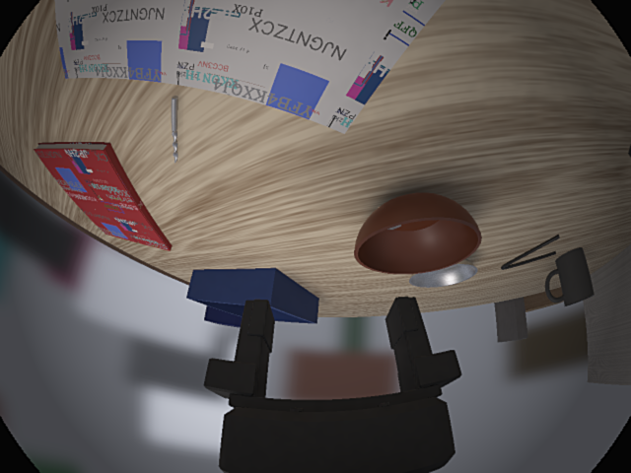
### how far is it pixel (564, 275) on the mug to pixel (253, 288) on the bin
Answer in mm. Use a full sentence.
Going straight from pixel (564, 275) on the mug to pixel (253, 288) on the bin covers 546 mm.

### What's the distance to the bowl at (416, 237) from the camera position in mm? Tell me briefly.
The bowl at (416, 237) is at a depth of 204 mm.

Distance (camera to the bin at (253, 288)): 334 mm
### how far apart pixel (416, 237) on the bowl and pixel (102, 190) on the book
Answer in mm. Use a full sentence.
Taking depth into account, pixel (416, 237) on the bowl and pixel (102, 190) on the book are 334 mm apart.

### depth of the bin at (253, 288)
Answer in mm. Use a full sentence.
Along the camera's viewing axis, the bin at (253, 288) is 334 mm out.

